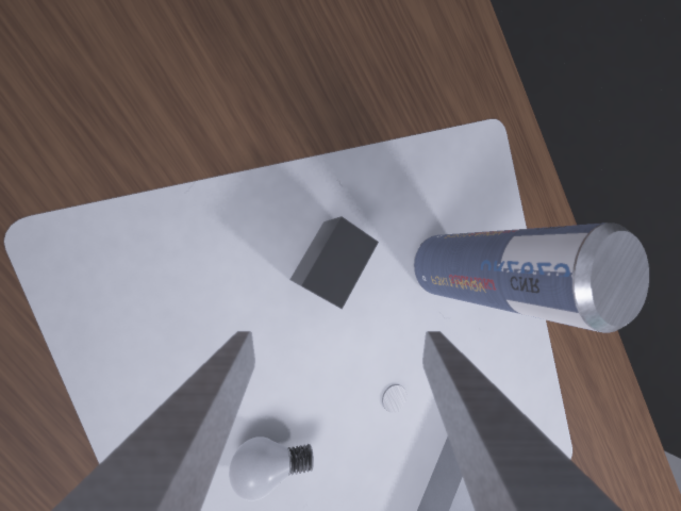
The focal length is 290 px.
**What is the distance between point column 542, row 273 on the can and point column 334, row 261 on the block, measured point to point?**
Roughly 11.2 cm

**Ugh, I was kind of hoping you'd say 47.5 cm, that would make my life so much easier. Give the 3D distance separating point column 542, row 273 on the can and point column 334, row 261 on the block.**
Roughly 11.2 cm

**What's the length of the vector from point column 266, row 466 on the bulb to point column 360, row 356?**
Roughly 9.8 cm

